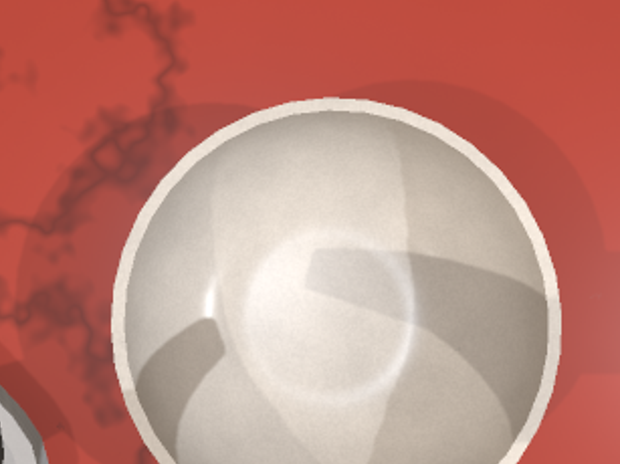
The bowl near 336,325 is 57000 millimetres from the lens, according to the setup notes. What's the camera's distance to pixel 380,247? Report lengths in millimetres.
around 214 millimetres
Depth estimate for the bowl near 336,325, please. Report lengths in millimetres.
57000 millimetres can't be right. It looks like about 212 millimetres.
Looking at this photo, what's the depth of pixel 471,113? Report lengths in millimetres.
around 223 millimetres
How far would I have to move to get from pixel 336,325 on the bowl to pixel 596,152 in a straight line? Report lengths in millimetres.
around 87 millimetres
